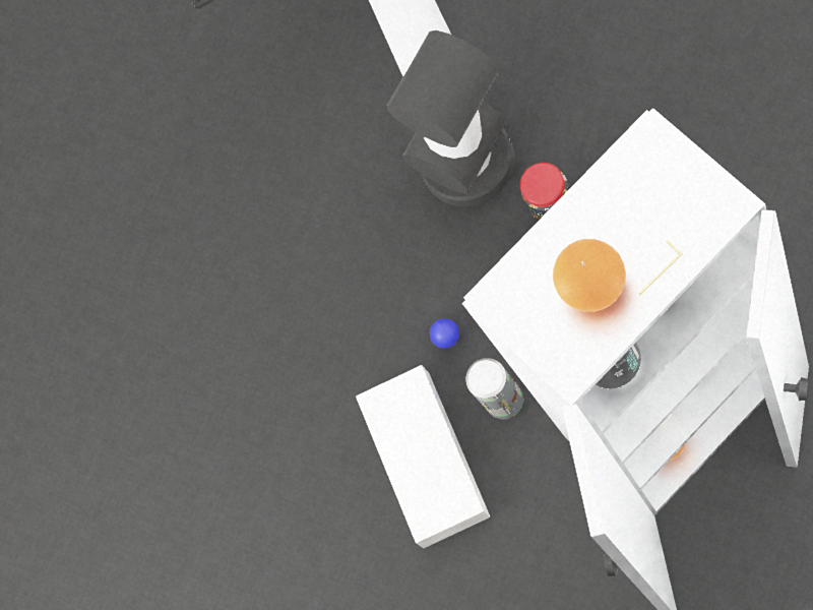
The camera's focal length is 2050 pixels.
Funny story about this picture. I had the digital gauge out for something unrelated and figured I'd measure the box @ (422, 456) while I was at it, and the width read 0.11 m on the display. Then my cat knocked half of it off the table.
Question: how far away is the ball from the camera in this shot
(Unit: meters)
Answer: It's 3.01 m away.

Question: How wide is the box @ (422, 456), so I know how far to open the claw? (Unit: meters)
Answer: 0.11 m

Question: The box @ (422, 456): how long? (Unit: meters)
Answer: It's 0.24 m long.

